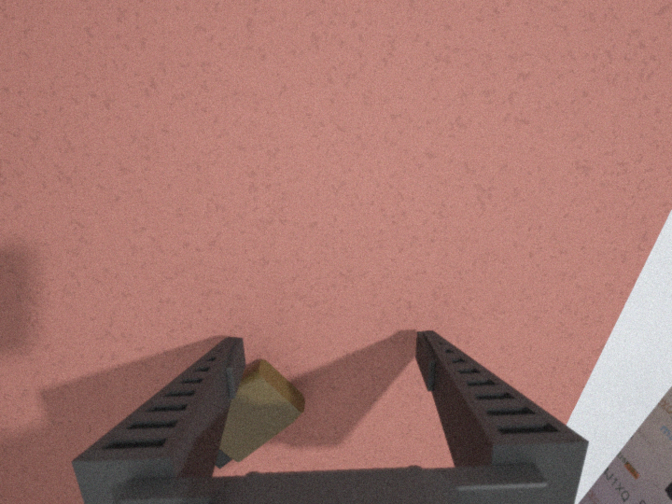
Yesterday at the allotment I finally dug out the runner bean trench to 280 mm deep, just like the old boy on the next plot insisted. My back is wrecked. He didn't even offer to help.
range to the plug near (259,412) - 163 mm
